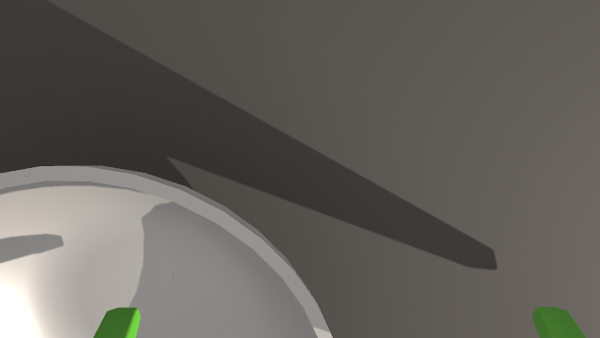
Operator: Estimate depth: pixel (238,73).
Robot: 0.116 m.
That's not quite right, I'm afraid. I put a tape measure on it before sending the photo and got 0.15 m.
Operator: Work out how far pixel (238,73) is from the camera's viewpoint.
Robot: 0.15 m.
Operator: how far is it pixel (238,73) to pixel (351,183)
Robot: 0.049 m.
